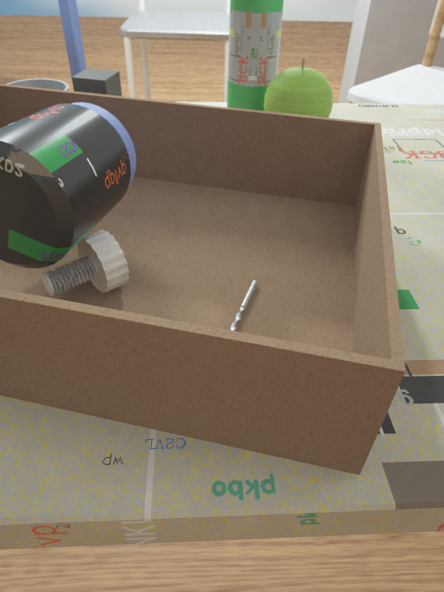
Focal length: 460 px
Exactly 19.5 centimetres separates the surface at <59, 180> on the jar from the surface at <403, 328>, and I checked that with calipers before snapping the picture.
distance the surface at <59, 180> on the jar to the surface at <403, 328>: 19.5 centimetres
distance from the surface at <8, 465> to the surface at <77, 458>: 2.7 centimetres
